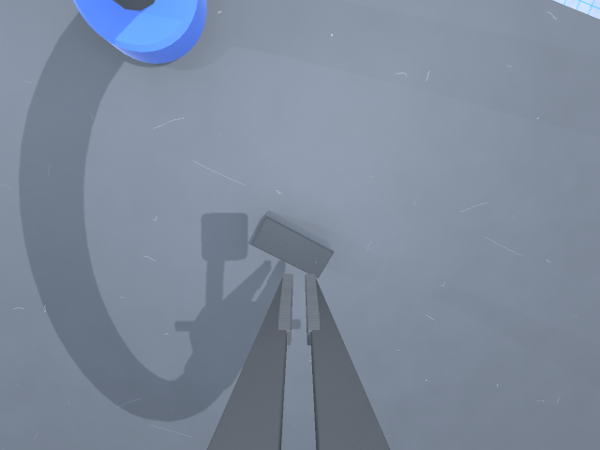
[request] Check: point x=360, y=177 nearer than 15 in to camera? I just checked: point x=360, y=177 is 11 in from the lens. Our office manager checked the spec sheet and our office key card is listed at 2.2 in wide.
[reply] yes
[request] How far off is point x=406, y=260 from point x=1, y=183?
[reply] 20 in
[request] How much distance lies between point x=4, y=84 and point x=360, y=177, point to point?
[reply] 16 in
